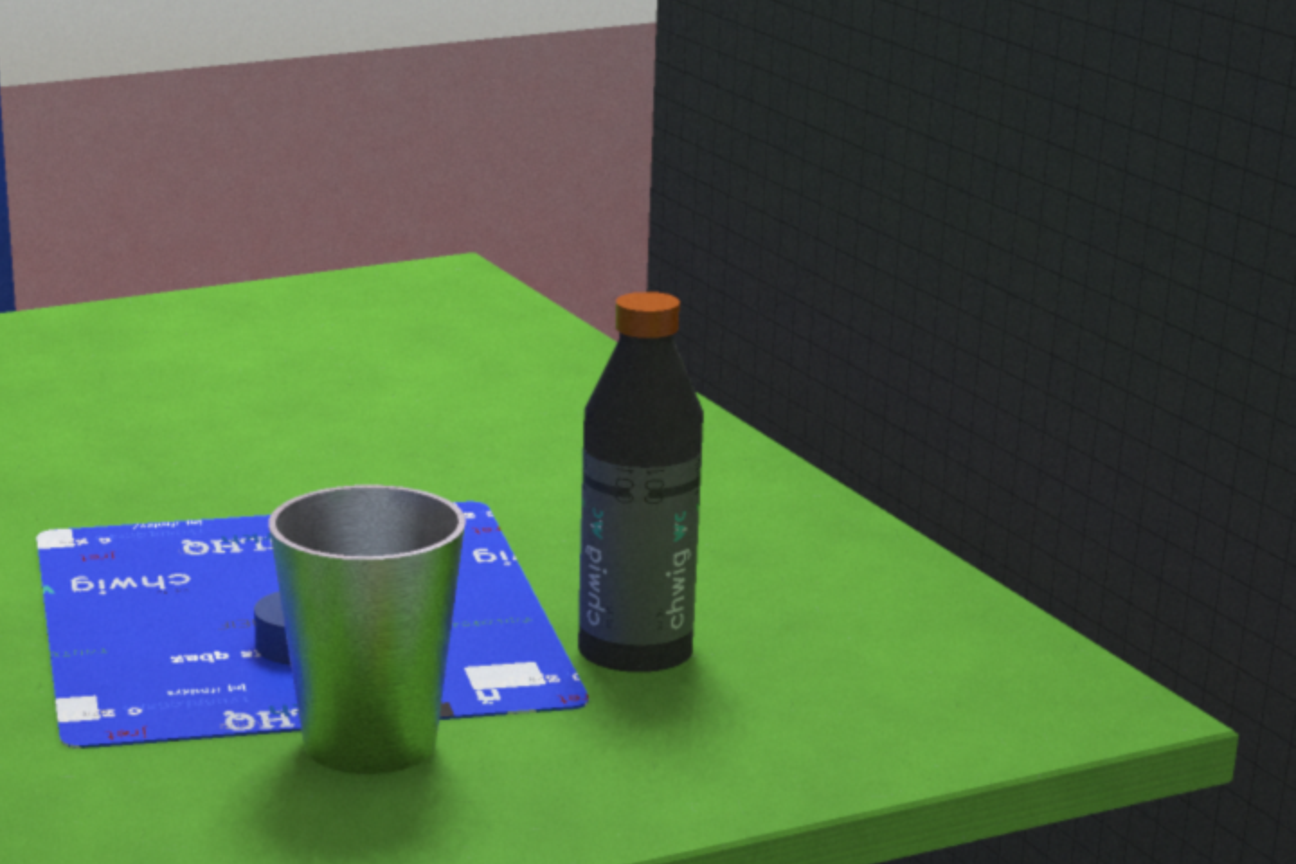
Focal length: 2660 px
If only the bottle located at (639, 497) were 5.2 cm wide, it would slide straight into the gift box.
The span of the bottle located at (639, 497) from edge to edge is 5.6 cm.
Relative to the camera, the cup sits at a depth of 117.3 cm.
